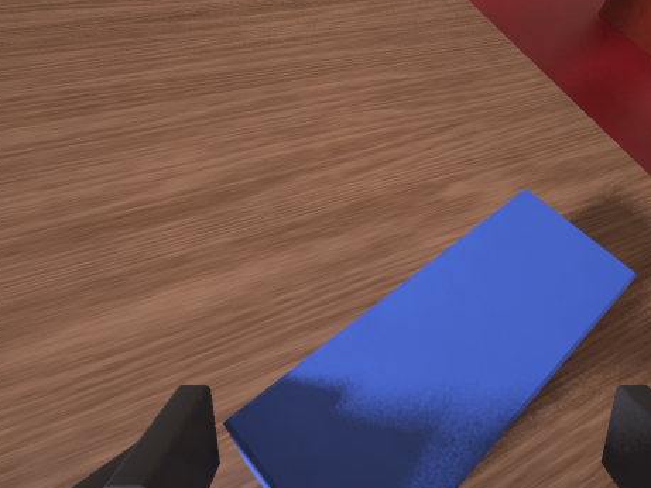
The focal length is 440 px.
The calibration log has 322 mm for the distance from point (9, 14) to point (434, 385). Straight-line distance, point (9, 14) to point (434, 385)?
322 mm
